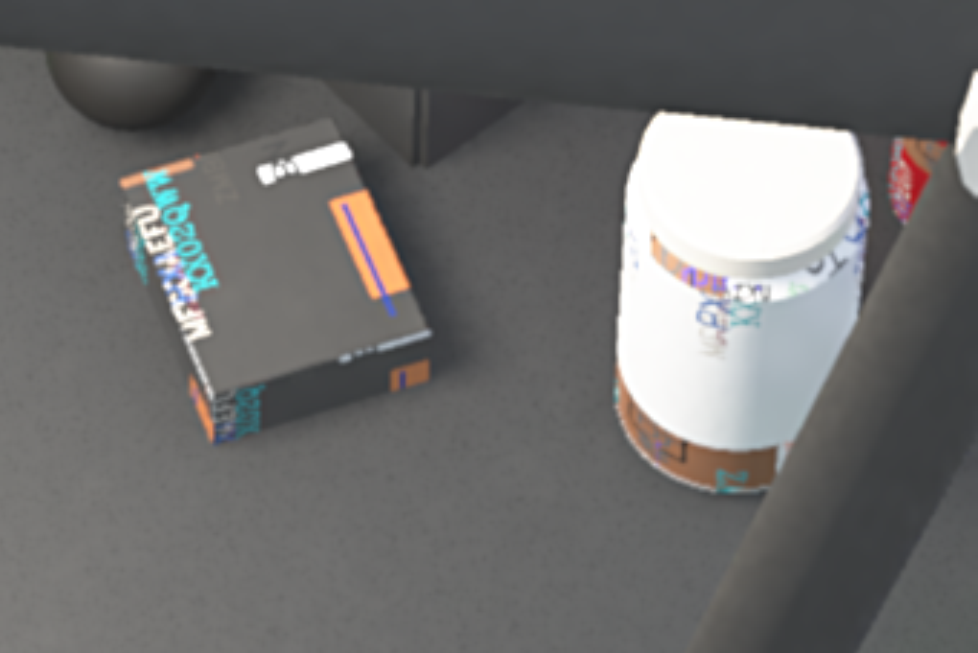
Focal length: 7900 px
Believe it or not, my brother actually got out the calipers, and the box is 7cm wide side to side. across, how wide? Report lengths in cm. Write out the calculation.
Actual size = 7.0 cm (as stated)
No estimate is needed, so the answer is 7.0 cm.
